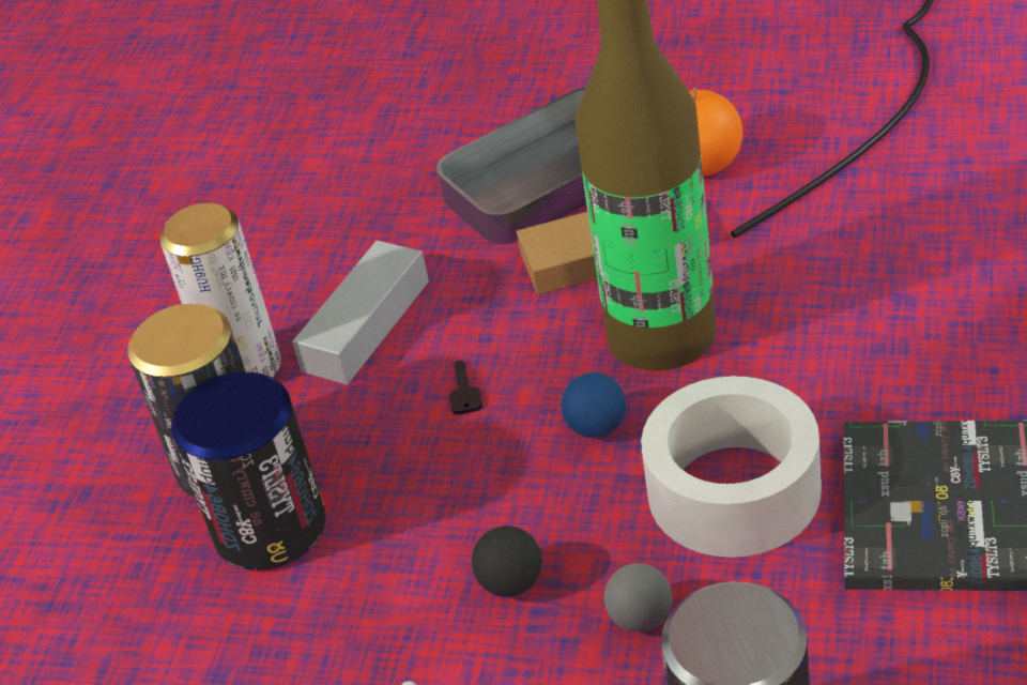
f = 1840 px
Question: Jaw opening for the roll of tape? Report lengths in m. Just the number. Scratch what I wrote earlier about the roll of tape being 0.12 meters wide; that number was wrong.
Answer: 0.105

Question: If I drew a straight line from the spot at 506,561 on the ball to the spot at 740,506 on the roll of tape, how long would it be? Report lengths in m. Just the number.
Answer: 0.142

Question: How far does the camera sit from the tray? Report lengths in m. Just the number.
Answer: 1.422

